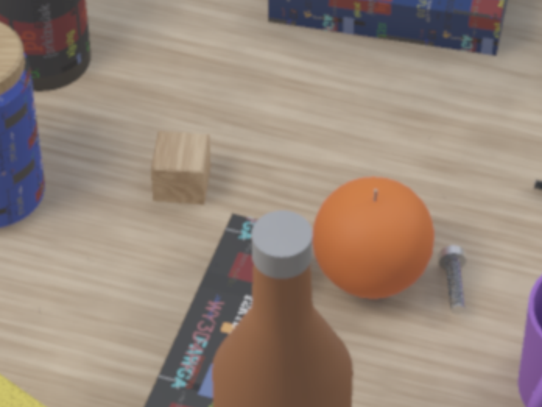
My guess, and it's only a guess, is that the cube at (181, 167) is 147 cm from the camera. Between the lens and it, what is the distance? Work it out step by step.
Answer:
Actual size ≈ 3.9 cm
Edge pixels: (151, 165), (209, 169)
Apparent size = √((209 - 151)² + (169 - 165)²) = 58 px
Focal length ≈ 2040 px
Depth = focal length · actual size / apparent size = 2040 · 3.9 / 58 = 137.2 cm
